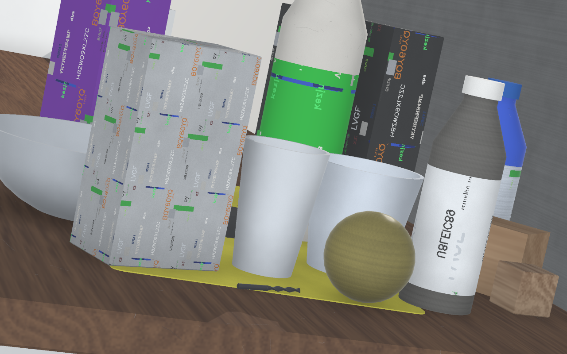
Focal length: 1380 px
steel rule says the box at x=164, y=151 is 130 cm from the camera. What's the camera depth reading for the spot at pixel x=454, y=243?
138.4 cm
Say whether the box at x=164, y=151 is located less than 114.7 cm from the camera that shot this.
nope
